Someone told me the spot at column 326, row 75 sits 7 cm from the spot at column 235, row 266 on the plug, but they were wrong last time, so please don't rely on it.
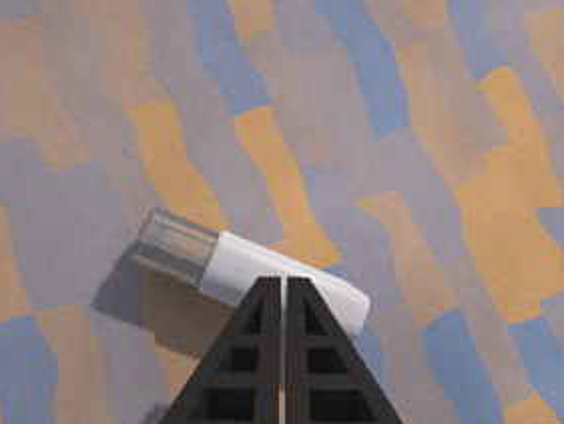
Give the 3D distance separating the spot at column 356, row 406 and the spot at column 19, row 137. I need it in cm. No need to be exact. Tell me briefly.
Roughly 9 cm.
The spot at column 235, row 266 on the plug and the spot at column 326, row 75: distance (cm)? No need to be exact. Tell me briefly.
Estimated: 6 cm.
